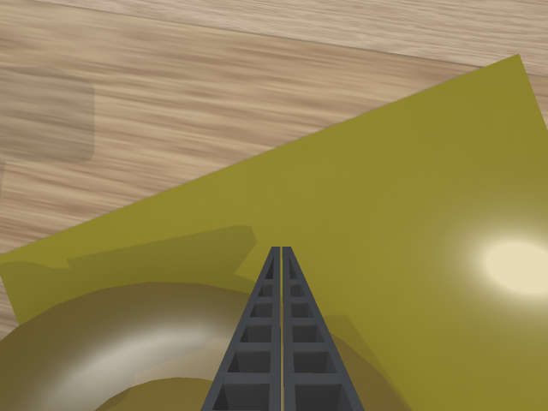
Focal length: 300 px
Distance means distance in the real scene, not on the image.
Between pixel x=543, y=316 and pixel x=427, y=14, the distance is 0.812 m.
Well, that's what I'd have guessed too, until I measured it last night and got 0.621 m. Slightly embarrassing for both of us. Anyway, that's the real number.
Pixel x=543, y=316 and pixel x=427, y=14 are 0.621 m apart.
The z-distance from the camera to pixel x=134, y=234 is 0.107 m.
